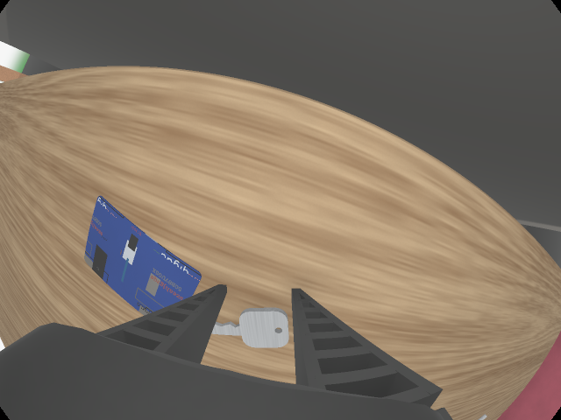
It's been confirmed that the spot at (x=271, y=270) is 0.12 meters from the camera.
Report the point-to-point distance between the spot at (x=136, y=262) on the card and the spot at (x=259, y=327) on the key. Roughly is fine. 0.09 meters
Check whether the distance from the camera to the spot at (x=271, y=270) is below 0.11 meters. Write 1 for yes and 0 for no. 0
